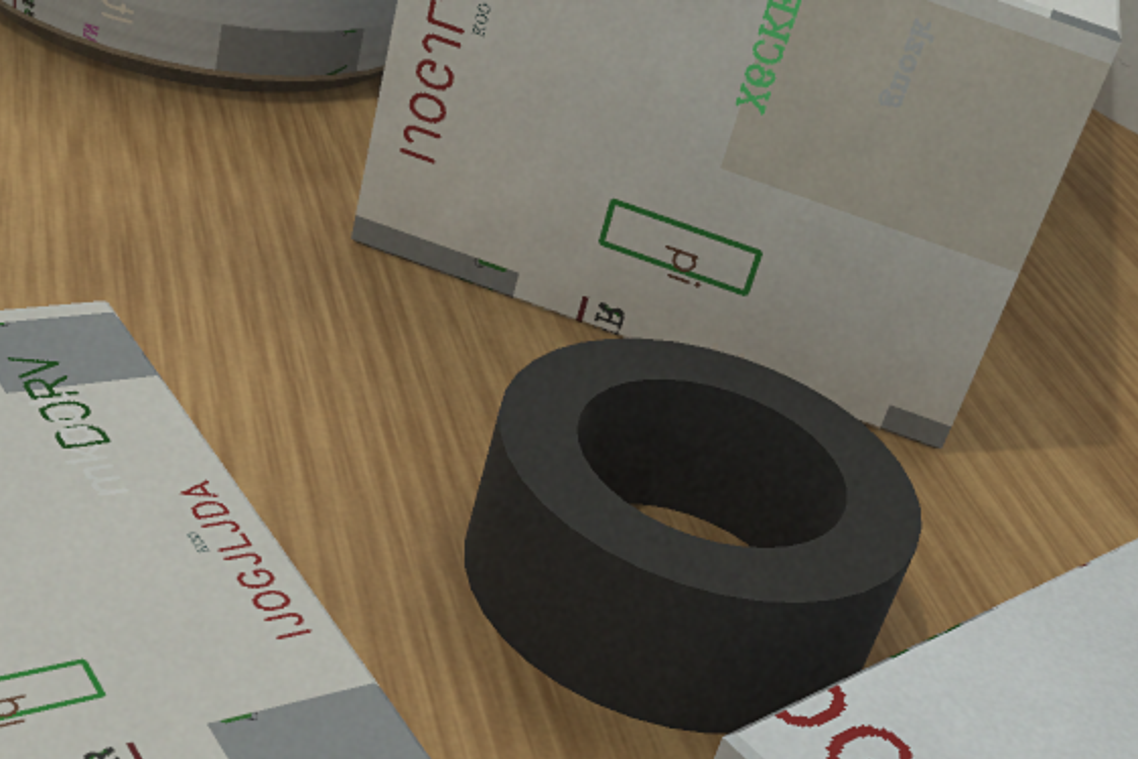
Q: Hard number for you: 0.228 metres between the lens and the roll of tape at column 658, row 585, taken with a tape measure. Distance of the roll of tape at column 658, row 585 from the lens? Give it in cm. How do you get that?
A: Depth = 22.8 cm (as stated)
There's nothing to calculate: the depth is 22.8 cm.
